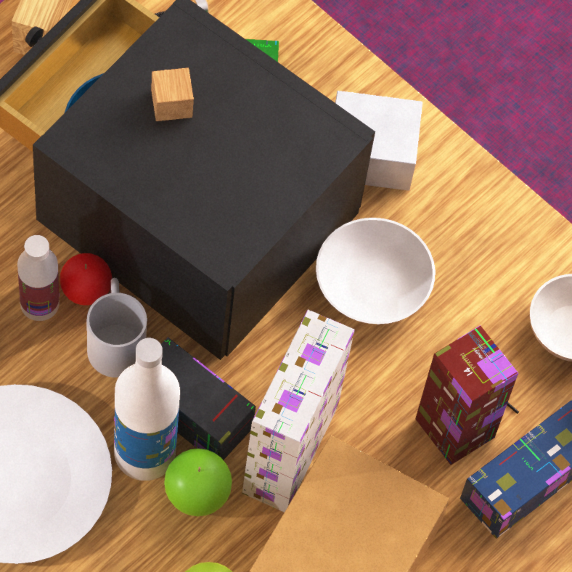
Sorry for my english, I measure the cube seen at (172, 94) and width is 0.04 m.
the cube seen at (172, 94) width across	0.04 m.
